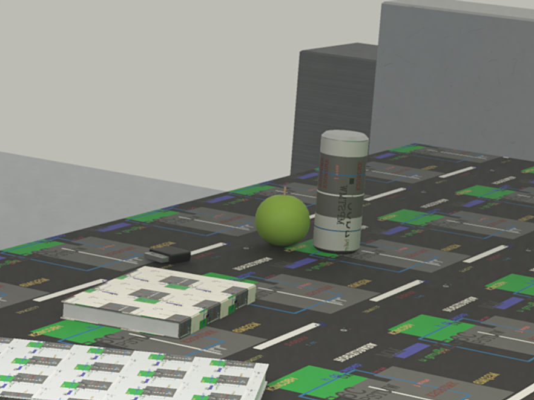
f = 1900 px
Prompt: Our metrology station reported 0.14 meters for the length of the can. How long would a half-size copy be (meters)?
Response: 0.07 meters

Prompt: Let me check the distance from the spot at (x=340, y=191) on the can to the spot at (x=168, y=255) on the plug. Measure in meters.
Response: 0.22 meters

